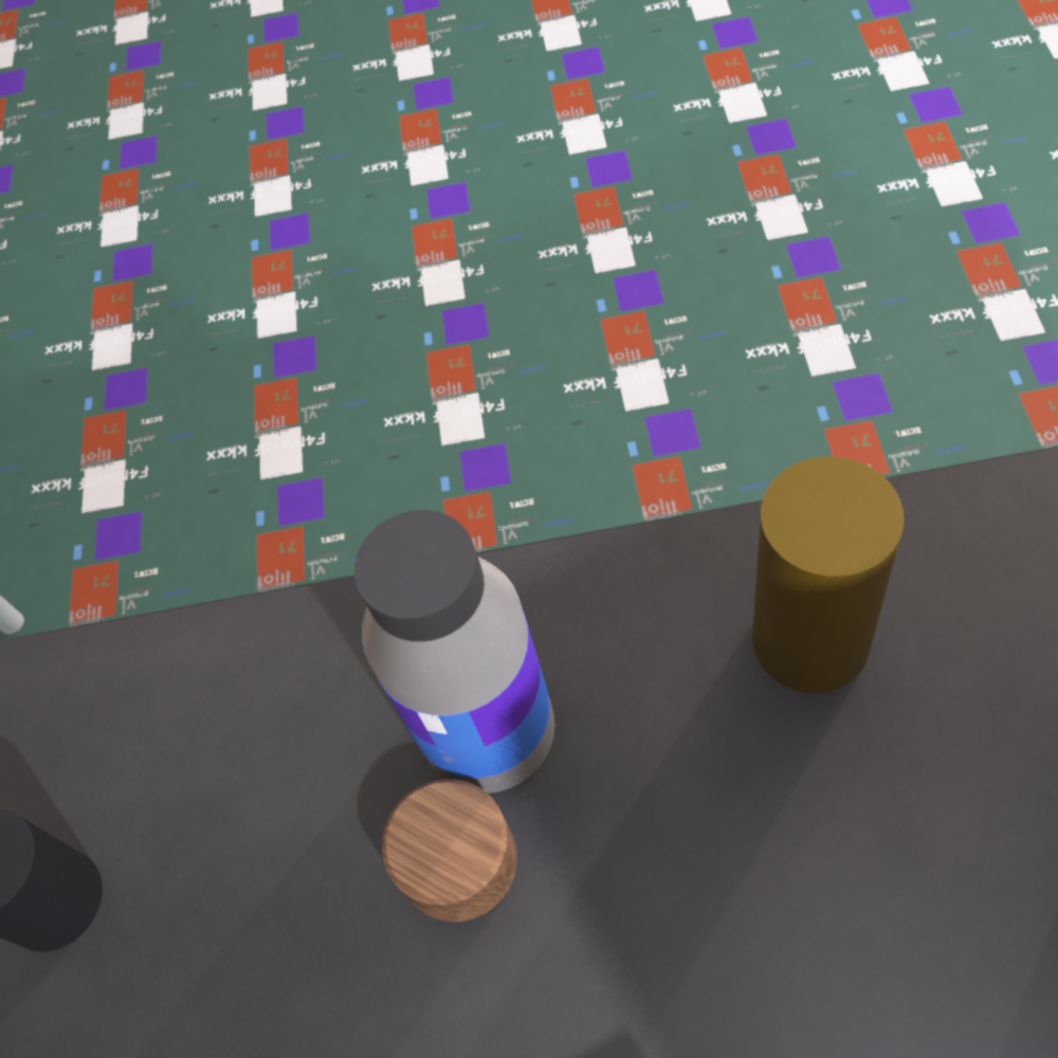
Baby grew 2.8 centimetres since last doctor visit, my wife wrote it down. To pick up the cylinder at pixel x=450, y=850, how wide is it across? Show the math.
Distance ≈ 34.1 cm
Opposite edges: (392, 879), (506, 822)
Apparent size = √((506 - 392)² + (879 - 822)²) = 127 px
Focal length ≈ 1200 px
Real size = distance · apparent size / focal length = 34.1 · 127 / 1200 = 3.6 cm
